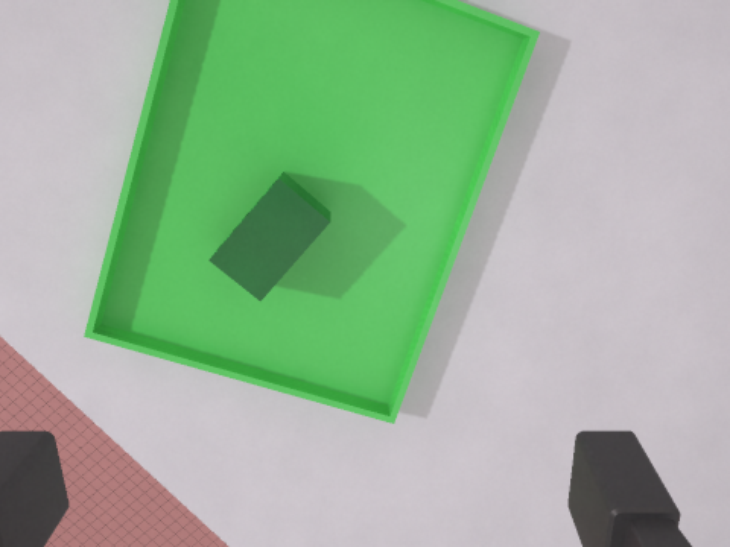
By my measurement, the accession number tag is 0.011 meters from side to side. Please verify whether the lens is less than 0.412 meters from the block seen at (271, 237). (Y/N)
Y.
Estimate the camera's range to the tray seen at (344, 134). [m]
0.354 meters.
